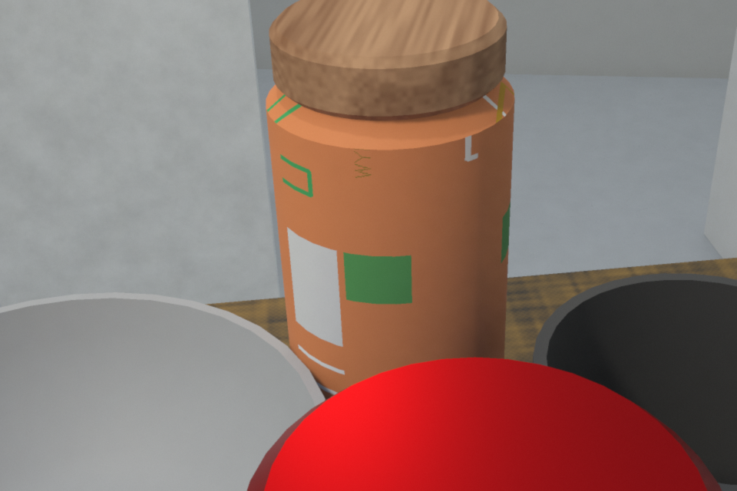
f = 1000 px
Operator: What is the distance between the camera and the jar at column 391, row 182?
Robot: 22.5 cm.
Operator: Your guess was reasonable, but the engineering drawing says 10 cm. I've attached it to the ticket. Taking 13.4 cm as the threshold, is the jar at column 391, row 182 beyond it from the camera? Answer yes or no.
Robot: No.
